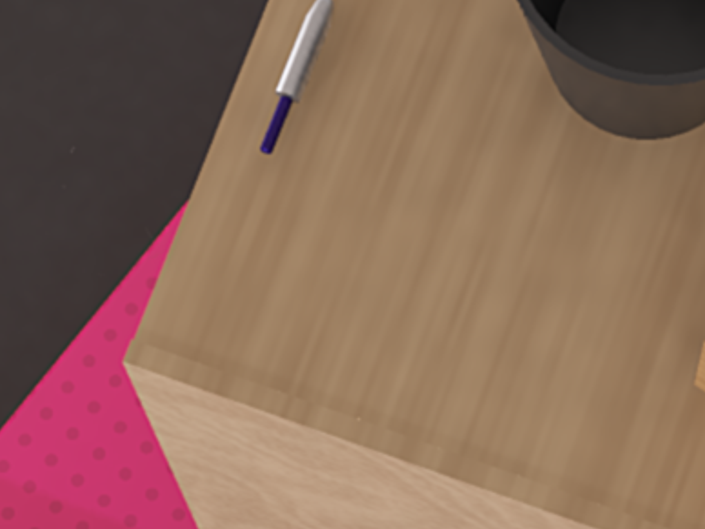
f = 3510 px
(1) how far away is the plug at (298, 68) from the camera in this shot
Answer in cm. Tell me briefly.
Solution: It's roughly 102.6 centimeters from the lens.
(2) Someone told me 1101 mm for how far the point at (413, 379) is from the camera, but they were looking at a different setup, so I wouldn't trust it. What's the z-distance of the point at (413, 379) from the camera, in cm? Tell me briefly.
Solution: I'd estimate 100.8 centimeters.
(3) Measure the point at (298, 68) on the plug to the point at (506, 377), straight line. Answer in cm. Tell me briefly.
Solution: Straight line: 10.9 centimeters.
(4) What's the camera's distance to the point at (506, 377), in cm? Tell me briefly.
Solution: 100.7 centimeters.
